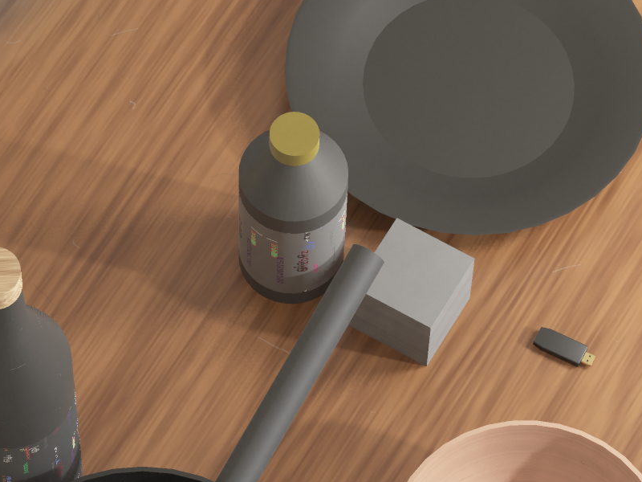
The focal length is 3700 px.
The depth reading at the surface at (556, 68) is 2.42 meters.
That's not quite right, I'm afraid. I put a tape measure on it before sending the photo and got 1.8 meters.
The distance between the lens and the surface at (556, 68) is 1.8 meters.
